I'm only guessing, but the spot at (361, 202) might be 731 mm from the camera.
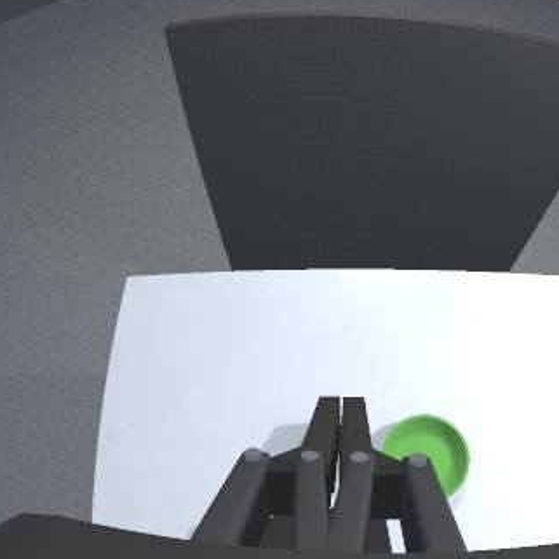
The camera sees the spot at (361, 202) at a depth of 826 mm.
